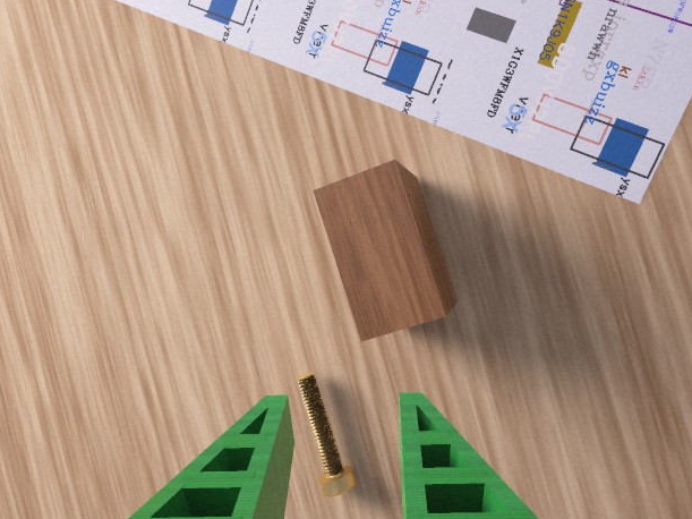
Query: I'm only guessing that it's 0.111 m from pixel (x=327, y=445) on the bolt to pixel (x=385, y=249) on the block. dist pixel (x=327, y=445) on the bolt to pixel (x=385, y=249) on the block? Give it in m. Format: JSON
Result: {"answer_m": 0.093}
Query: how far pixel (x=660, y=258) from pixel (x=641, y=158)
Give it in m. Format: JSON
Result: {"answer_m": 0.038}
